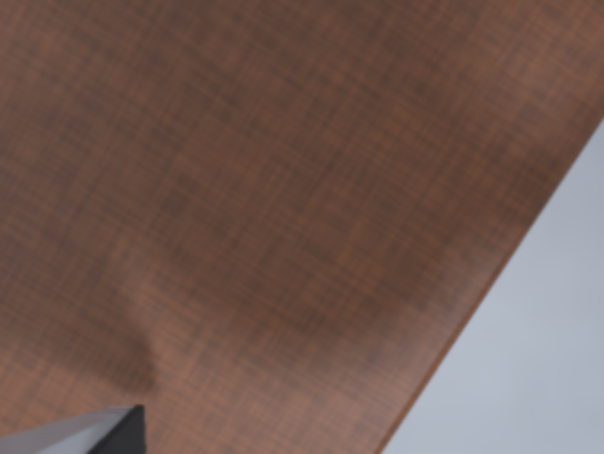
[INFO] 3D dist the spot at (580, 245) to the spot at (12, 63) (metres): 0.7
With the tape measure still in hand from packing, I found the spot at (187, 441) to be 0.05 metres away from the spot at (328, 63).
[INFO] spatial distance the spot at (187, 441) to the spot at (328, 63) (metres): 0.05
